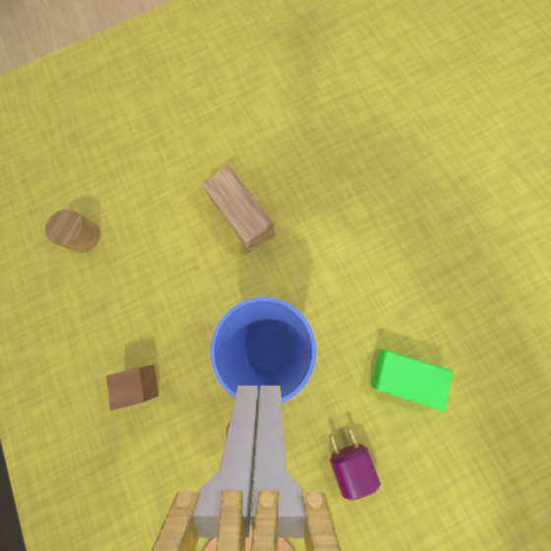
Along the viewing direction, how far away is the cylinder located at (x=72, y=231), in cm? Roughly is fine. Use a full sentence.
Seen from the camera, the cylinder located at (x=72, y=231) lies at a depth of 33 cm.
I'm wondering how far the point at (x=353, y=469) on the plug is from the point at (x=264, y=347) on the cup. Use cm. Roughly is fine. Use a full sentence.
The straight-line distance between the point at (x=264, y=347) on the cup and the point at (x=353, y=469) on the plug is 14 cm.
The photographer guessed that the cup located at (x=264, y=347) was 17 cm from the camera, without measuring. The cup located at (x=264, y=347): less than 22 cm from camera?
No.
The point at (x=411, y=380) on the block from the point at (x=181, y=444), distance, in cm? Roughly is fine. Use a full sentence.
The segment joining the point at (x=411, y=380) on the block and the point at (x=181, y=444) has a length of 24 cm.
